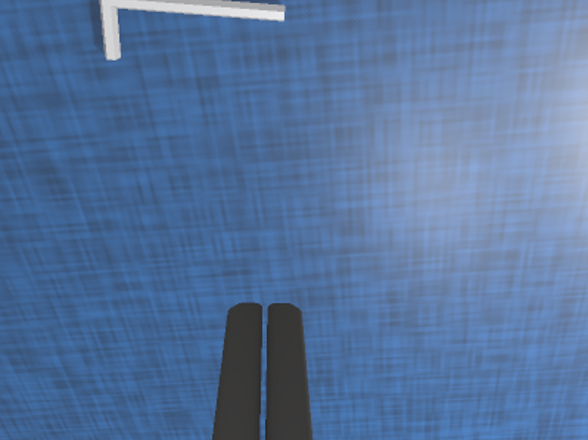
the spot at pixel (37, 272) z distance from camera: 0.307 m
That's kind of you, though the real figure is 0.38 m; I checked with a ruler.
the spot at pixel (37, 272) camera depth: 0.38 m
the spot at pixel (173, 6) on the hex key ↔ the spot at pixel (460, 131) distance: 0.149 m
